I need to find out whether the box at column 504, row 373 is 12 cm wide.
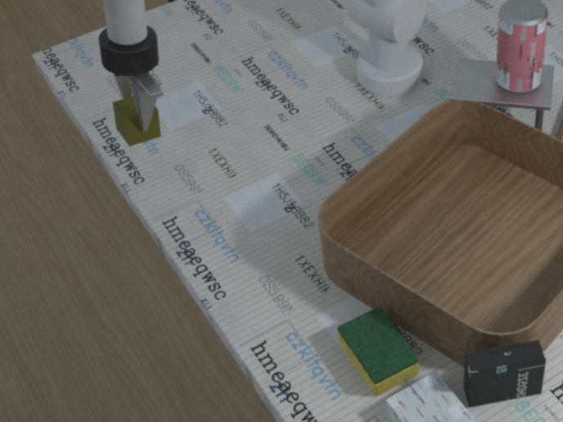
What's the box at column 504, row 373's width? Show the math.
Distance: about 105.8 cm
Edge pixels: (464, 381), (544, 366)
Apparent span = sqrt((544 - 464)^2 + (381 - 366)^2) = 81 px
Focal length: about 960 px
True span = distance * apparent span / focal length = 105.8 * 81 / 960 = 8.9 cm
